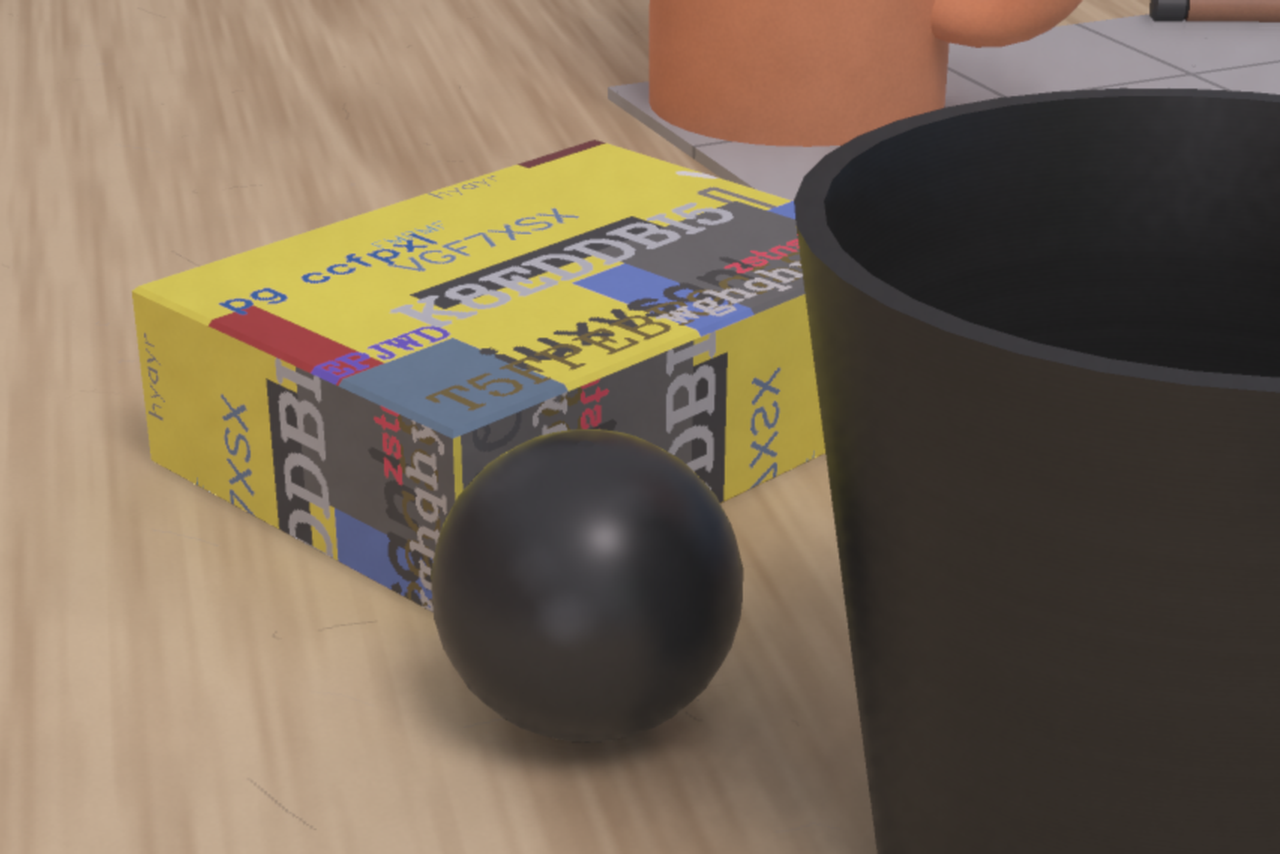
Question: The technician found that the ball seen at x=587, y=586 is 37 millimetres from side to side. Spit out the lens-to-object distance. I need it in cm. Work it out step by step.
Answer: Real span: about 3.7 cm (given)
Endpoints: (477, 696), (696, 476)
Apparent span = sqrt((696 - 477)^2 + (696 - 476)^2) = 310 px
Focal length: about 2220 px
Depth = focal length * real span / apparent span = 2220 * 3.7 / 310 = 26.5 cm
